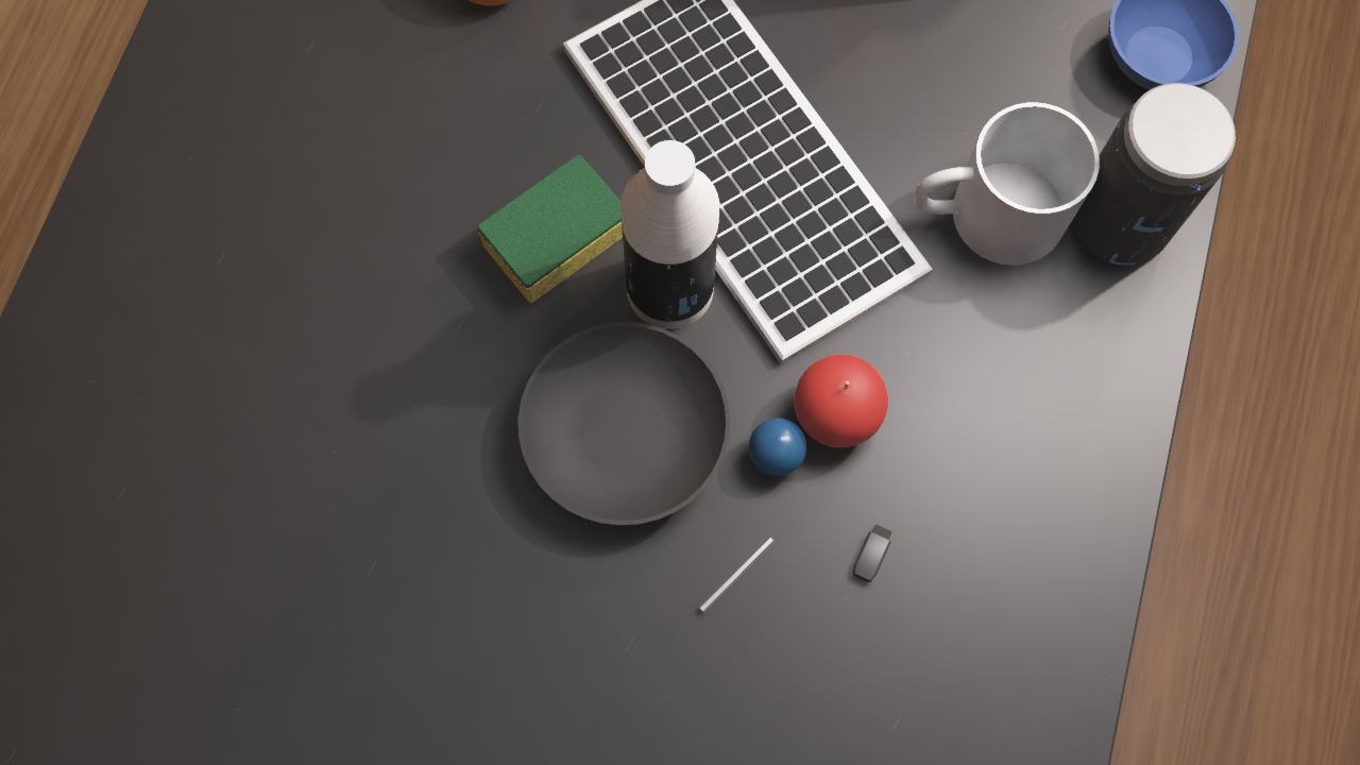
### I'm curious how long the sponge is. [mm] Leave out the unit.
96

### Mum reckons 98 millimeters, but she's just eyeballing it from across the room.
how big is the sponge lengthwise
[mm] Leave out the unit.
96

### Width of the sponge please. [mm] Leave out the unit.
67

